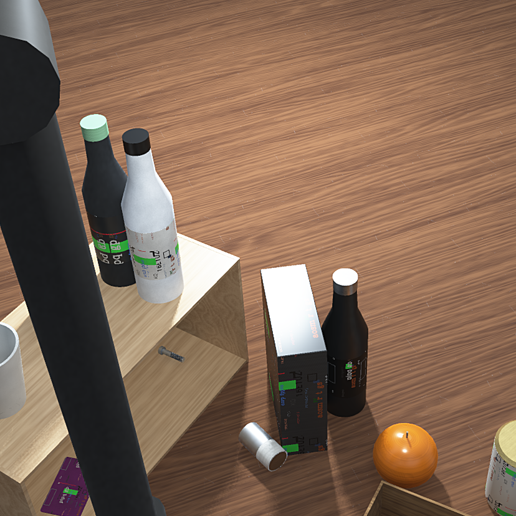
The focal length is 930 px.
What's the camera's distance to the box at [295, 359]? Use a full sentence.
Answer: Seen from the camera, the box at [295, 359] lies at a depth of 109.2cm.
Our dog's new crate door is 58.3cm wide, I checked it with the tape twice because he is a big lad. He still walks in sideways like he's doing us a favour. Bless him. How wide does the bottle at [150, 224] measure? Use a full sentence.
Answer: In reality, the bottle at [150, 224] is 5.8cm wide.
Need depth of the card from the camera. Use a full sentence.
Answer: The distance from the camera to the card is 119.2cm.
